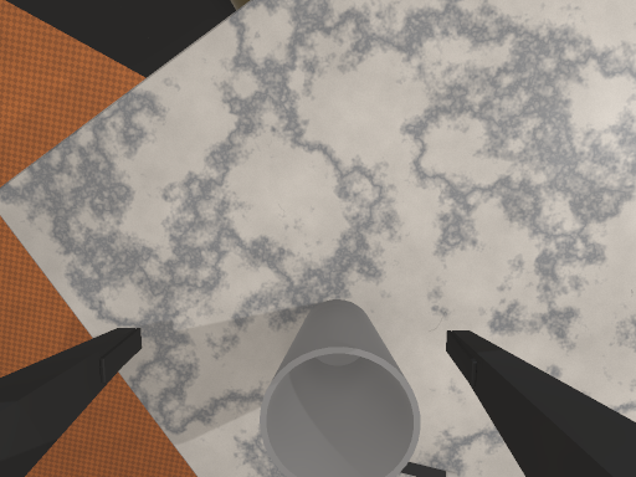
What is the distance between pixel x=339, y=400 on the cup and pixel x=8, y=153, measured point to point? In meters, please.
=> 1.14 m
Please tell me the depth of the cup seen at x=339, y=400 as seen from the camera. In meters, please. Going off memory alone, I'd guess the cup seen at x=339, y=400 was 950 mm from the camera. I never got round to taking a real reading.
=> 0.254 m
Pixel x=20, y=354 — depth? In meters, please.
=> 1.096 m
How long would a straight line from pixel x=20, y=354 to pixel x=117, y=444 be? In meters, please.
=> 0.351 m
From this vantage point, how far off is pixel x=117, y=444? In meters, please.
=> 1.121 m
